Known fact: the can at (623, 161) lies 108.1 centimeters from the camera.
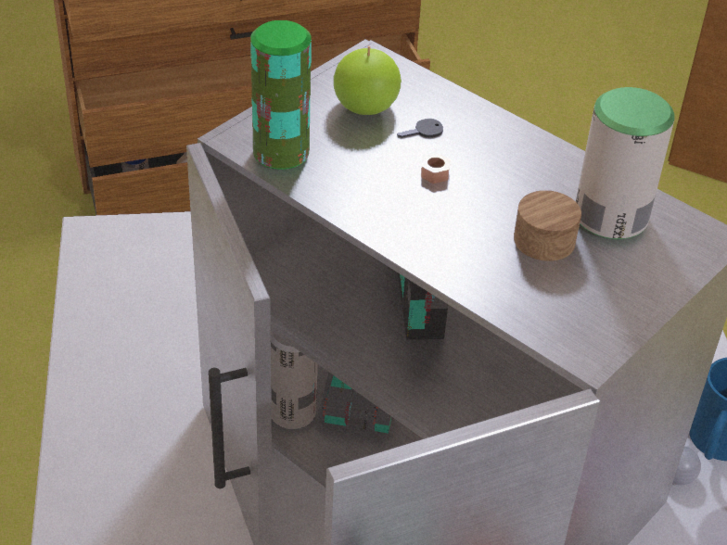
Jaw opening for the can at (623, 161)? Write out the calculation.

Depth = 108.1 cm (your figure)
Opposite edges: (584, 155), (661, 171)
Apparent size = sqrt((661 - 584)^2 + (171 - 155)^2) = 79 px
Focal length ≈ 1280 px
Real size = depth * apparent size / focal length = 108.1 * 79 / 1280 = 6.7 cm
